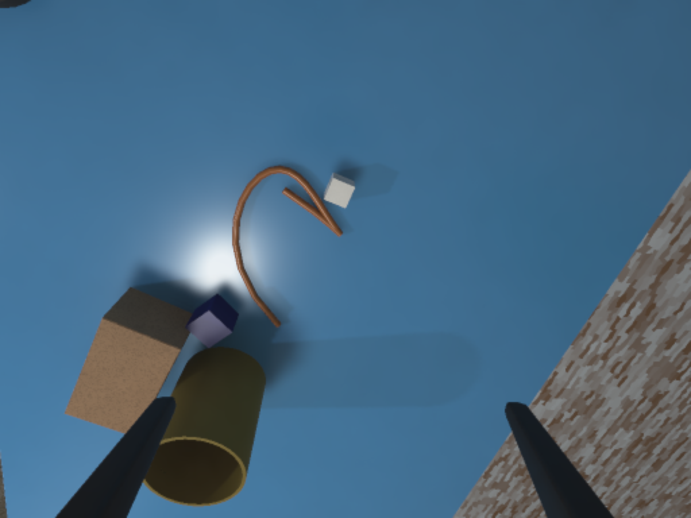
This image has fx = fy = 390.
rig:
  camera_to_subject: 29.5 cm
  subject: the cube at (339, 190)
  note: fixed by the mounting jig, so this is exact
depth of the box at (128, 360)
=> 32 cm.
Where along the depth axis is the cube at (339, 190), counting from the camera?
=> From what you told me, 29.5 cm.
